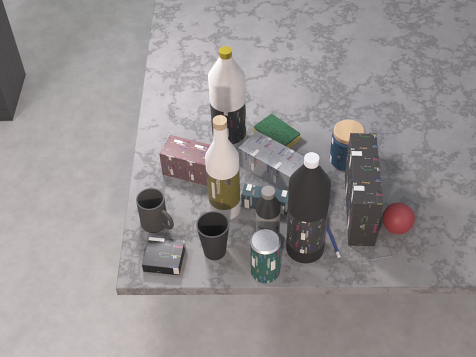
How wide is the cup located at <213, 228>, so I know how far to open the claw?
0.06 m.

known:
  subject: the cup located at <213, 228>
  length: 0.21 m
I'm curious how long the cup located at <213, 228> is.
0.21 m.

